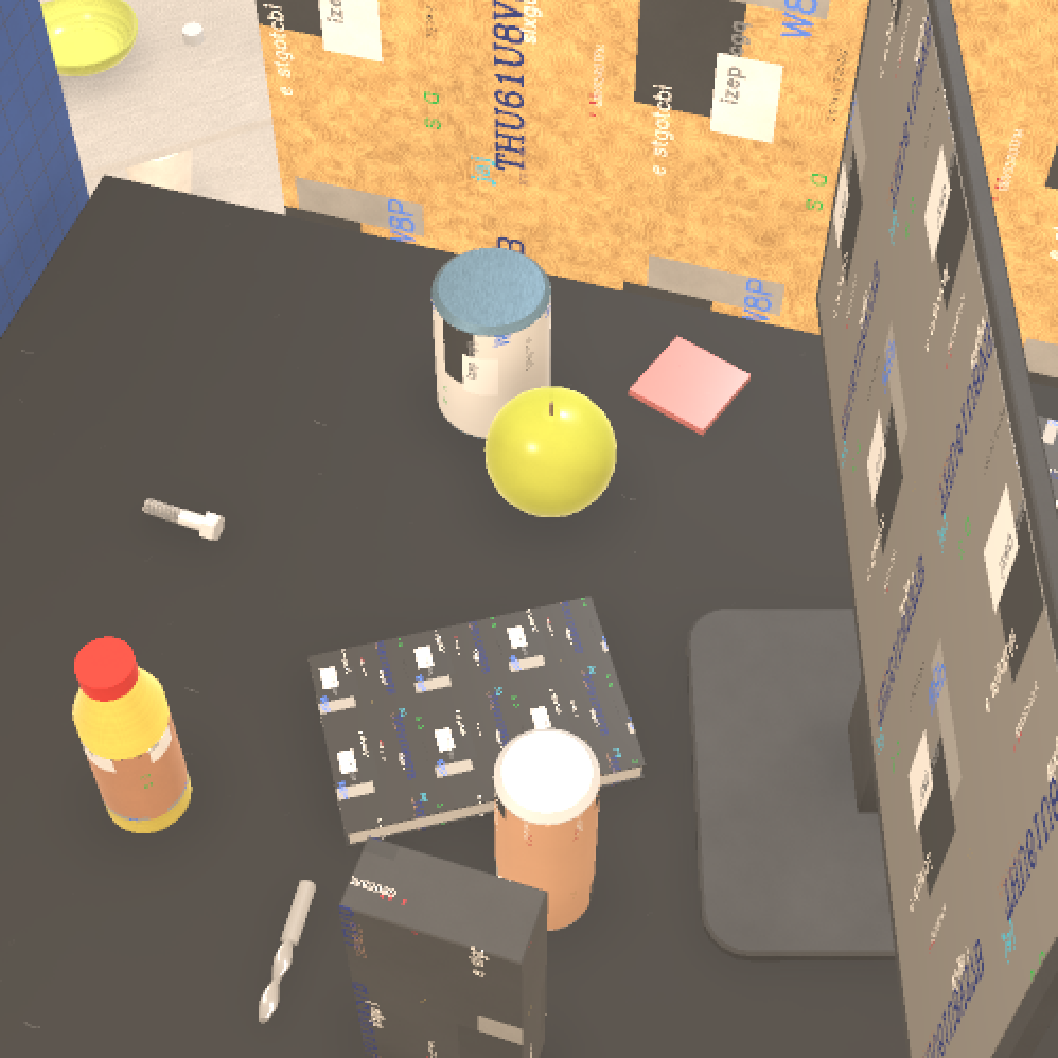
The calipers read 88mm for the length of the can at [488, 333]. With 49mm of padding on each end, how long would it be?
186mm
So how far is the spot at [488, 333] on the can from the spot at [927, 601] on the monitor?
323mm
